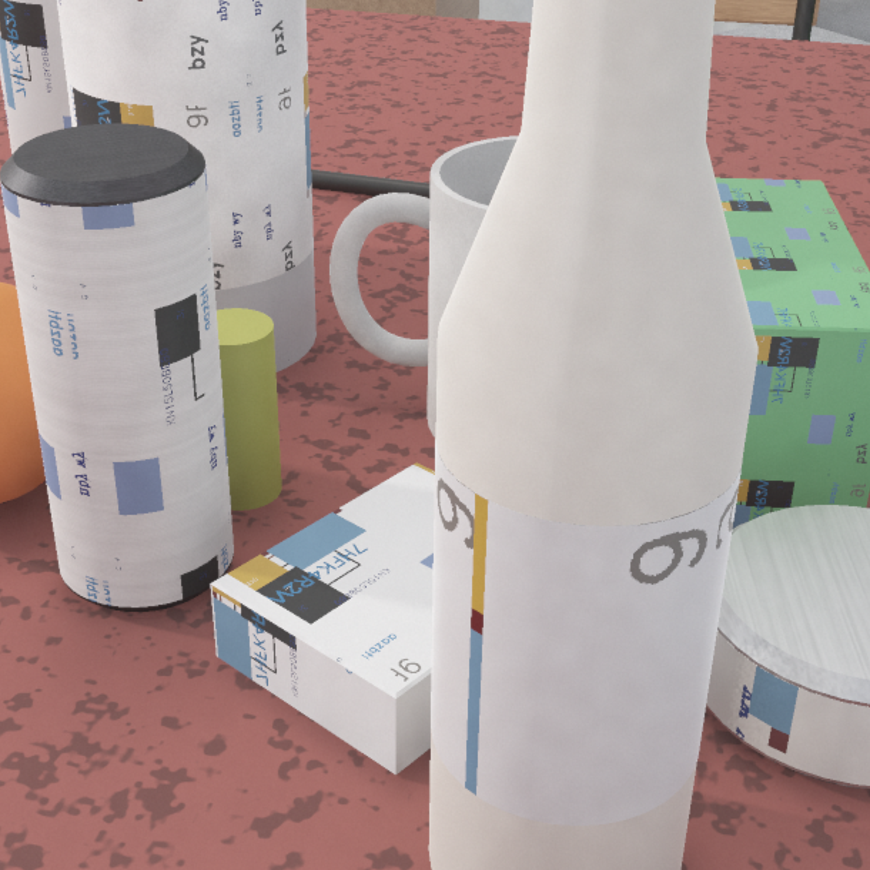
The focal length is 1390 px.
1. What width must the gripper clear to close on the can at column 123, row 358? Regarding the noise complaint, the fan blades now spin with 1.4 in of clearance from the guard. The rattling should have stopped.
2 in
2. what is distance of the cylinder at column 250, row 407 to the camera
17.3 in
